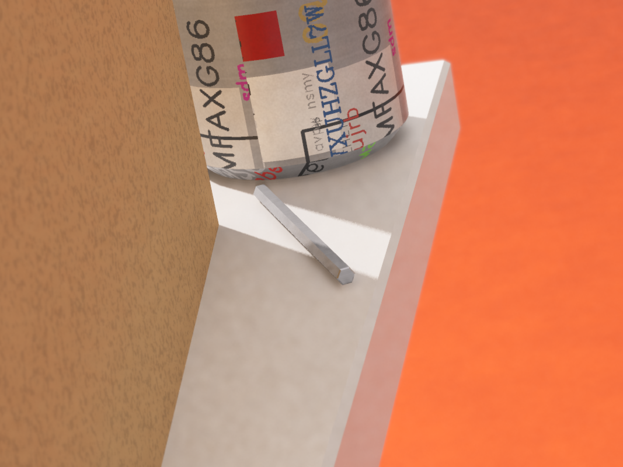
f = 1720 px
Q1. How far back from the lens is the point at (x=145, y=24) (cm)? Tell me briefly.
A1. The camera sees the point at (x=145, y=24) at a depth of 44.3 centimetres.

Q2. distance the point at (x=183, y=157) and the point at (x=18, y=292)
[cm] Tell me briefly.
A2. The point at (x=183, y=157) and the point at (x=18, y=292) are 19.1 centimetres apart.

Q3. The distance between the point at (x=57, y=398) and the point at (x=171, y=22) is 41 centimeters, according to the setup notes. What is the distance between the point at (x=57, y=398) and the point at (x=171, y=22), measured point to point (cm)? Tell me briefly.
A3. From the point at (x=57, y=398) to the point at (x=171, y=22) it is 41 centimetres.

